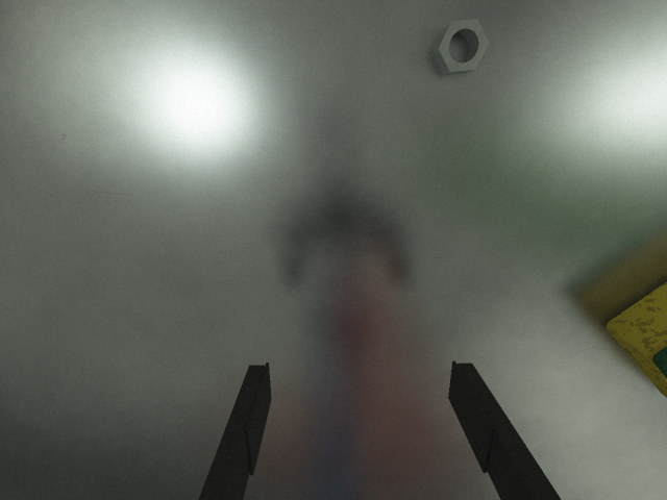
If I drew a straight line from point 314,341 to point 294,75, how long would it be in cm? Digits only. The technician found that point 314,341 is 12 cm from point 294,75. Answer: 12
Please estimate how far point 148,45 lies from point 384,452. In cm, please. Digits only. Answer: 22.9
